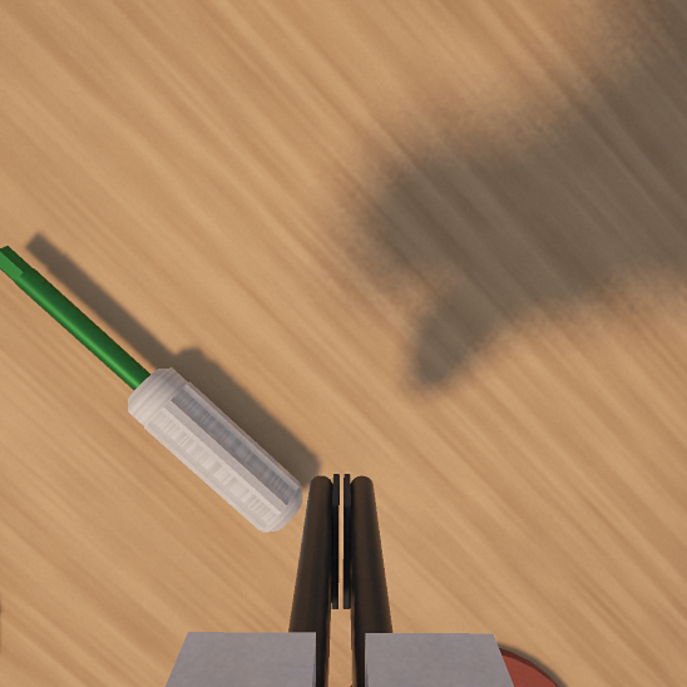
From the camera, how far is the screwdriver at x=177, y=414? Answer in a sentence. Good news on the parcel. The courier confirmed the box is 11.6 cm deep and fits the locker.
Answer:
Its depth is about 17.1 cm.
